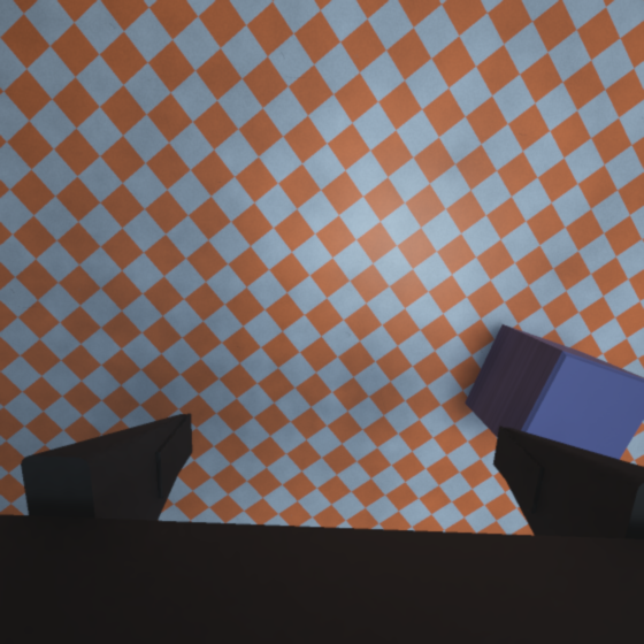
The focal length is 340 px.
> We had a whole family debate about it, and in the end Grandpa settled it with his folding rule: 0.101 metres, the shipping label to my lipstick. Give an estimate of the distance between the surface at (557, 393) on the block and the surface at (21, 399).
around 0.261 metres
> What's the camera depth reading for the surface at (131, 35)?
around 0.148 metres
